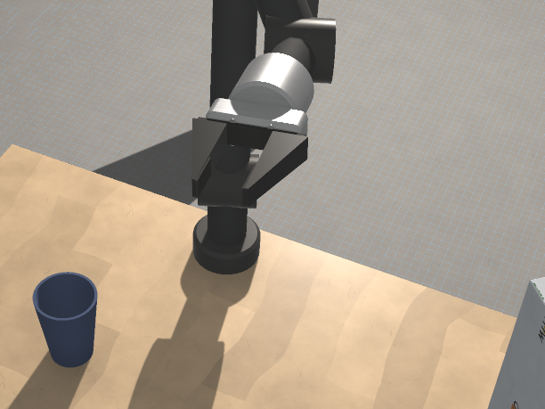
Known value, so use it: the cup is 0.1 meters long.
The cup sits 1.2 meters from the camera.
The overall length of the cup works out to 0.1 meters.
